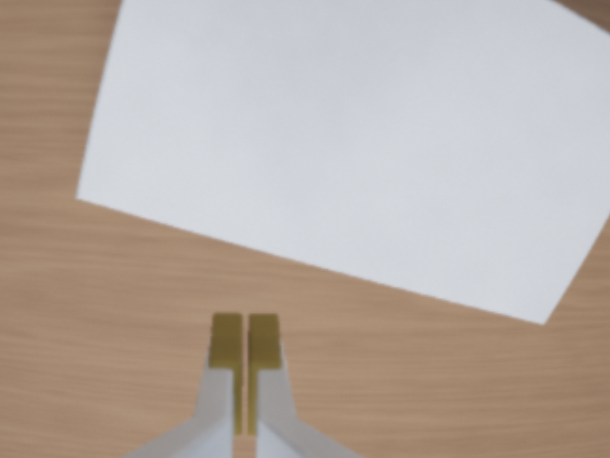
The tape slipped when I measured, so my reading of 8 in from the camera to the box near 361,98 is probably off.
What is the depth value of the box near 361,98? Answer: About 5 in
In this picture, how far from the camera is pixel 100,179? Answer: About 5 in
